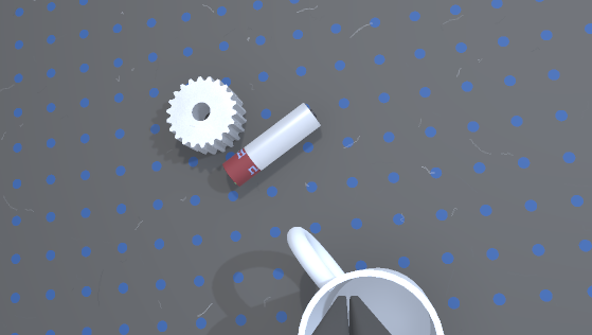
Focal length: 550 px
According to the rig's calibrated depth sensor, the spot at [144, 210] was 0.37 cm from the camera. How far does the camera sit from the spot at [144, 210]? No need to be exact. About 0.37 metres, going by the photo. Is 0.37 cm a typo?
